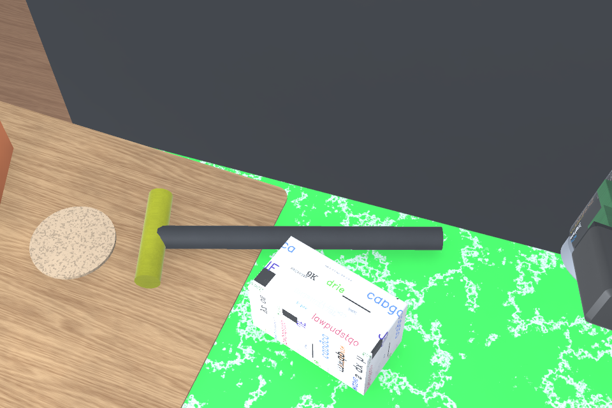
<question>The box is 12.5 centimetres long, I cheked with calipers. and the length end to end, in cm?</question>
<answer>12.5 cm.</answer>
